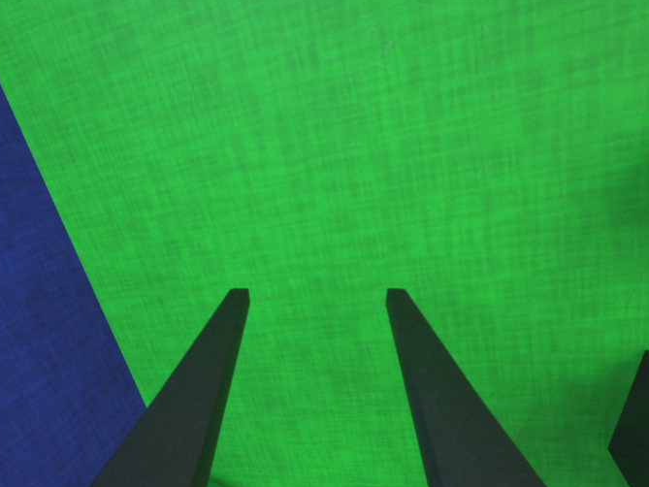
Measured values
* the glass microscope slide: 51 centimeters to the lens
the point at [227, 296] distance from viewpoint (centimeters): 12
